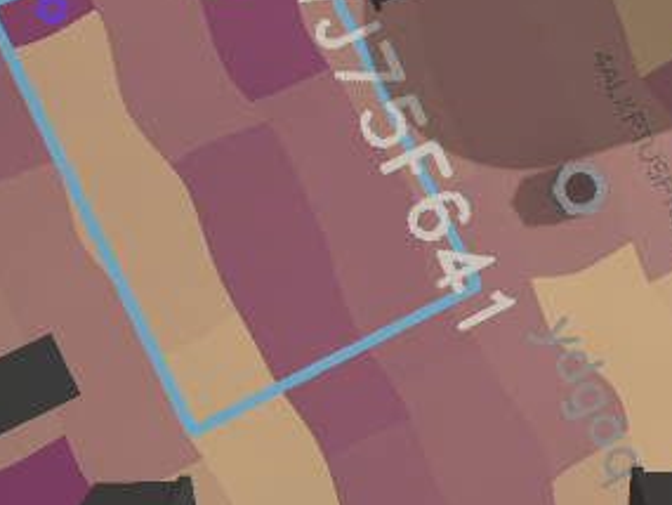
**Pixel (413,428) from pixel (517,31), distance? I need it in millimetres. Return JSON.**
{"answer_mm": 106}

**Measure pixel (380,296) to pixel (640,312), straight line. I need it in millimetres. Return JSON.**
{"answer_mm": 68}

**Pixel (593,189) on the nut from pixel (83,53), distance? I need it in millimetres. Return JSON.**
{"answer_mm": 132}

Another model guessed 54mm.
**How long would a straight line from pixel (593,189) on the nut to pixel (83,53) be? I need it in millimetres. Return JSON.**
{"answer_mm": 132}

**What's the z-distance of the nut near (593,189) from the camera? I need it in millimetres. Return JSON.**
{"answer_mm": 175}

